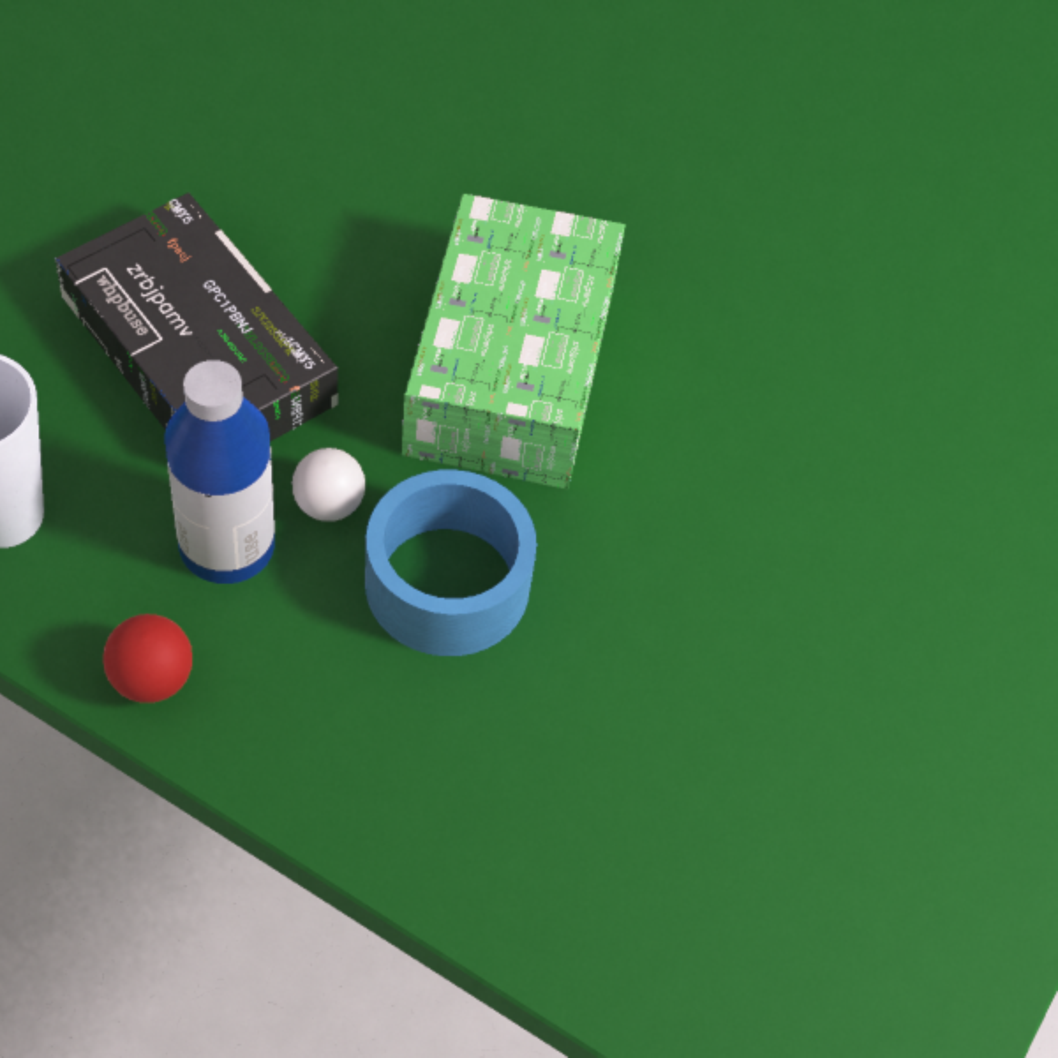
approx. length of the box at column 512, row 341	170mm.
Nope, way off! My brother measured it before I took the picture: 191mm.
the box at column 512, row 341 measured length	191mm.
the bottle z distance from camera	1164mm.
